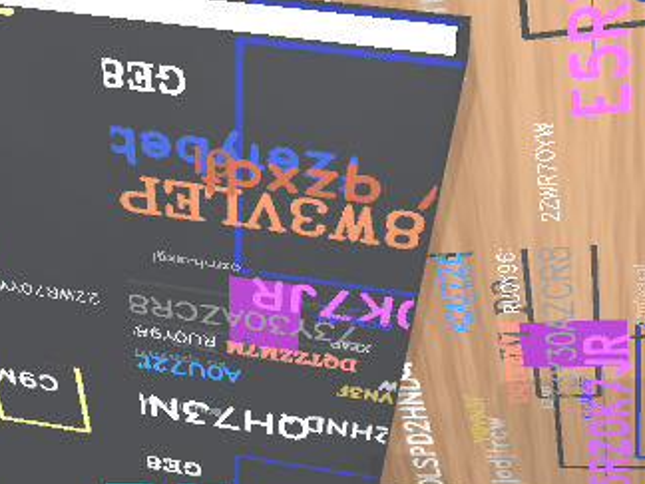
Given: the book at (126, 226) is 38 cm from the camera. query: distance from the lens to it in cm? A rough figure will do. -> 38
